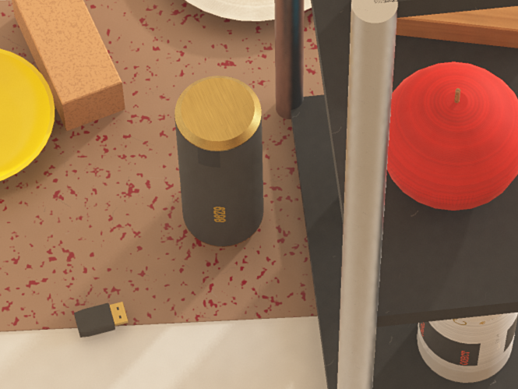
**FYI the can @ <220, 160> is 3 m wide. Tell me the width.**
That 3 m doesn't fit this picture. I'd estimate 0.05 m.

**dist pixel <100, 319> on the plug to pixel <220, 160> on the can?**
About 0.15 m

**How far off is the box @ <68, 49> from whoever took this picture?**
About 1.63 m

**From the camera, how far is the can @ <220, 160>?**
About 1.49 m

